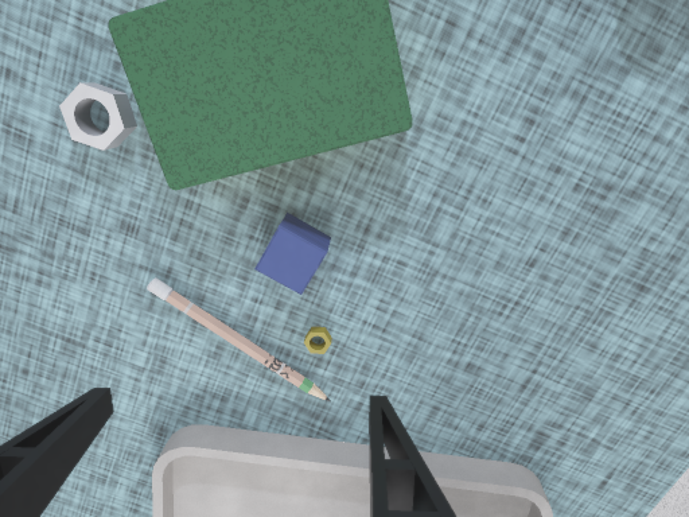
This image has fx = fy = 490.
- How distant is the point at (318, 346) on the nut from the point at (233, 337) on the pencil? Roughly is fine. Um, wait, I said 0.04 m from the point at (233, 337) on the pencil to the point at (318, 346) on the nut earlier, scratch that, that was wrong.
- Approximately 0.05 m.
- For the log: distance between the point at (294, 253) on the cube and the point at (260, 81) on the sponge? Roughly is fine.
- Straight line: 0.08 m.
